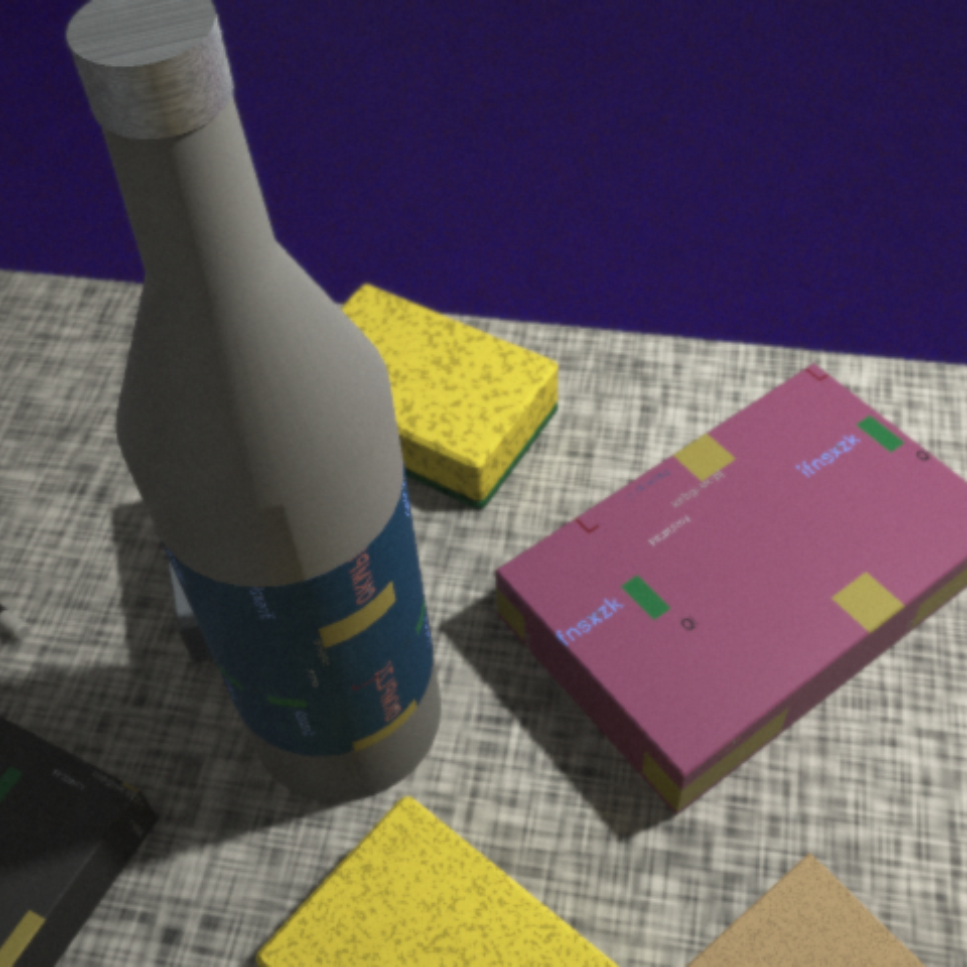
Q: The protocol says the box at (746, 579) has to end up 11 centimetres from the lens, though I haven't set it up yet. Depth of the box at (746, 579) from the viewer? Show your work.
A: Real size ≈ 18.0 cm
Endpoints: (574, 702), (910, 438)
Size in the image = √((910 − 574)² + (702 − 438)²) = 427 px
Focal length ≈ 1220 px
Depth = focal length × real size / size in the image = 1220 × 18.0 / 427 = 51.4 cm
